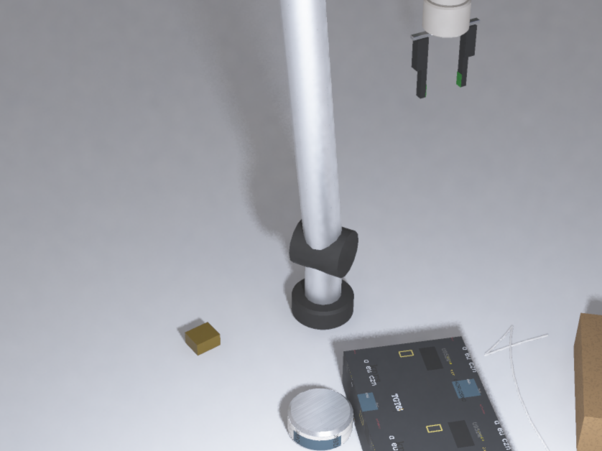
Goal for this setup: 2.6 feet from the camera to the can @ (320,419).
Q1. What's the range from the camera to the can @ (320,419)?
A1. 4.8 feet

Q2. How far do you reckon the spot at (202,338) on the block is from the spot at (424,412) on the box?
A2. 1.1 feet

